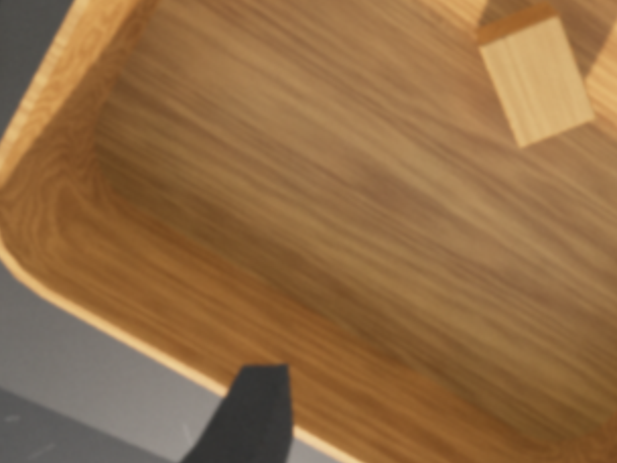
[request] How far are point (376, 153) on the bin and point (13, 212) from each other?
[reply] 5 inches.
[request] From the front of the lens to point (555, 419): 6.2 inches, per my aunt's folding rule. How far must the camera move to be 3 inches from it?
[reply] 3.2 inches.
